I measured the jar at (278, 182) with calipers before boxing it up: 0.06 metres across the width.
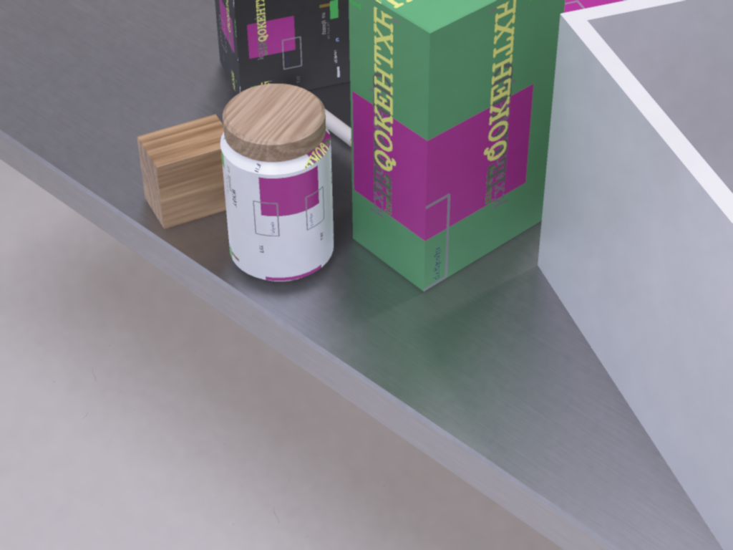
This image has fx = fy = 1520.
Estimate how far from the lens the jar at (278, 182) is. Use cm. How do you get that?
Real size: about 6.0 cm (given)
Opposite edges: (224, 185), (331, 180)
Apparent size = sqrt((331 - 224)^2 + (185 - 180)^2) = 107 px
Distance = focal length * real size / apparent size = 1520 * 6.0 / 107 = 85.2 cm
